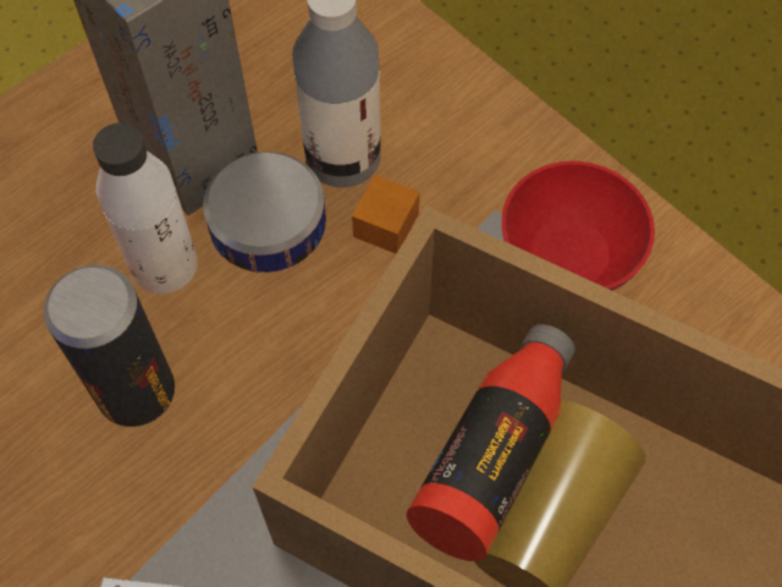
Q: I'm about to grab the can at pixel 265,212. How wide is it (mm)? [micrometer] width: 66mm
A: You said it's 66 mm.
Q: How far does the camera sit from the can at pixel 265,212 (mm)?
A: The depth is 622 mm.
